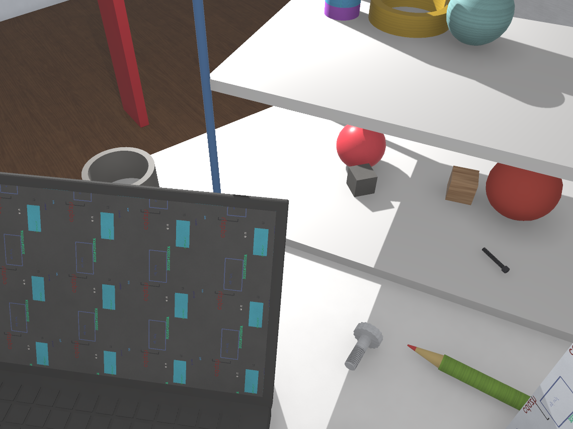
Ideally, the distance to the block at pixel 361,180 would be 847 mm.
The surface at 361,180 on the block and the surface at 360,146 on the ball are 46 mm apart.
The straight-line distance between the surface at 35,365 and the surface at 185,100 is 2172 mm.
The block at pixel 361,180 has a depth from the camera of 644 mm.
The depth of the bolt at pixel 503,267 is 573 mm.
